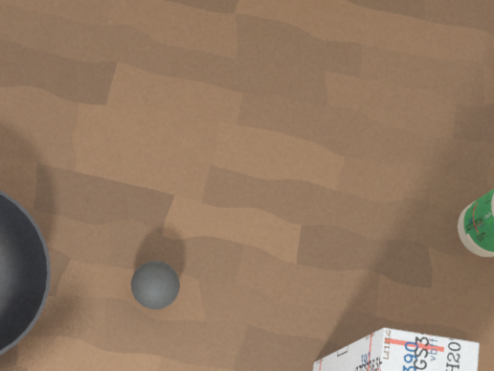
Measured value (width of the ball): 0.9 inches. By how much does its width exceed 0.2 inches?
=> That would be 0.7 inches.
